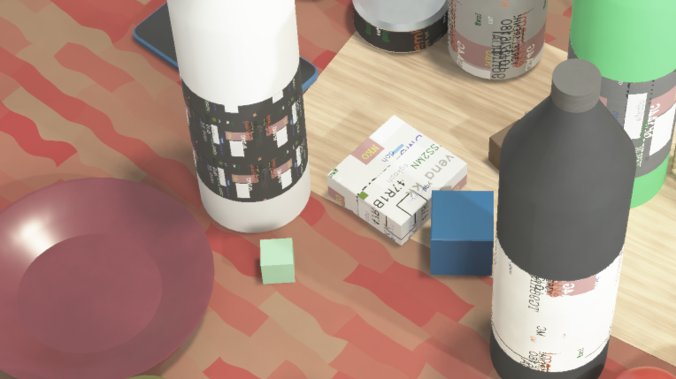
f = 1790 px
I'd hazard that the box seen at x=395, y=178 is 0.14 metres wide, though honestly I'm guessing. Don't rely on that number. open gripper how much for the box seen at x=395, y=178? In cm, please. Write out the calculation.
Distance from the camera ≈ 141.0 cm
Edge pixels: (358, 215), (435, 142)
Size in the image = √((435 − 358)² + (215 − 142)²) = 106 px
Physical size = distance from the camera × size in the image ÷ focal length = 141.0 × 106 ÷ 1790 = 8.3 cm
